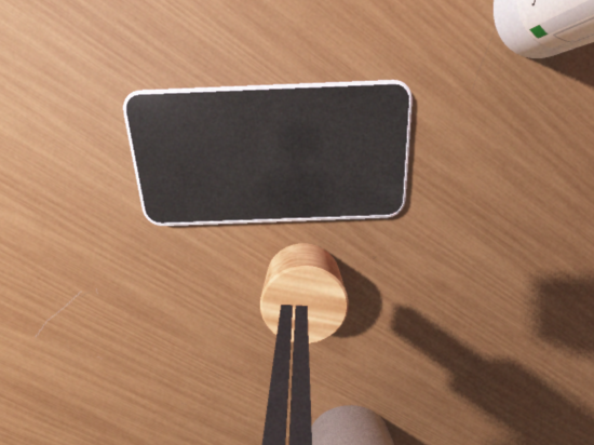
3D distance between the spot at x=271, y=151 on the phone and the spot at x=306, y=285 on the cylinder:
7.3 centimeters
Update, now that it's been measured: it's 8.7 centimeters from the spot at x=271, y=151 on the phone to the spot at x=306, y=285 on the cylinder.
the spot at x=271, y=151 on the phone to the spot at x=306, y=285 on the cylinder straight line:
8.7 centimeters
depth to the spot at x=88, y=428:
25.4 centimeters
